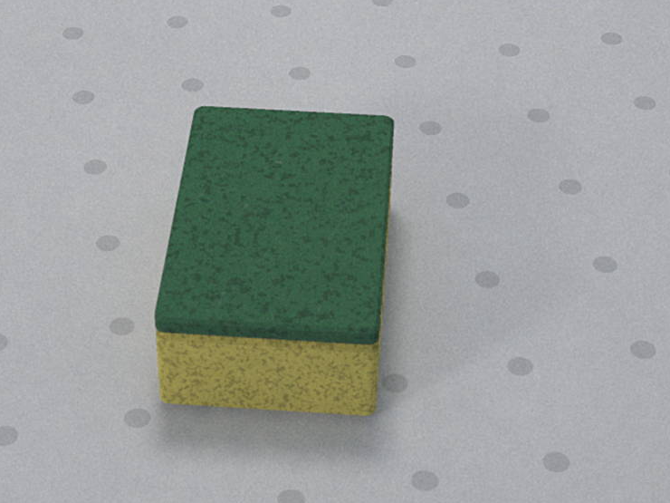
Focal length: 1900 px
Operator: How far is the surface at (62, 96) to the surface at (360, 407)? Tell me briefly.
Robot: My estimate is 6.8 in.
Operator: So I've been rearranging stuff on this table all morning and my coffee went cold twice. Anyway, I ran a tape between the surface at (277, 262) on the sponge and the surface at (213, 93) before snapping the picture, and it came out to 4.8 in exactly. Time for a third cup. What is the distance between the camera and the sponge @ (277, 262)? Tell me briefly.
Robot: The camera is 19.7 in from the sponge @ (277, 262).
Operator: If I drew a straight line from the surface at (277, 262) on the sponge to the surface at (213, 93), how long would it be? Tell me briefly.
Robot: Based on your figure, 4.8 in.
